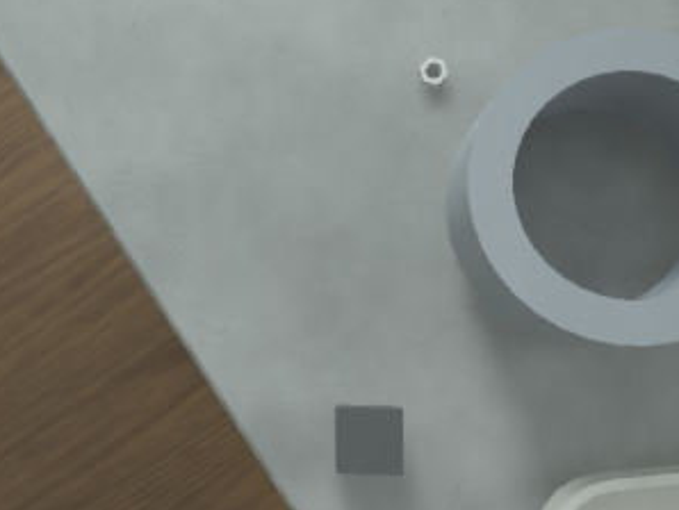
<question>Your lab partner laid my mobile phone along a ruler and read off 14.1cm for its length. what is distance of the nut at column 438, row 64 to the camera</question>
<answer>36.3cm</answer>
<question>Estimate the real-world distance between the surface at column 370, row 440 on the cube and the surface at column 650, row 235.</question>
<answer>13.2cm</answer>
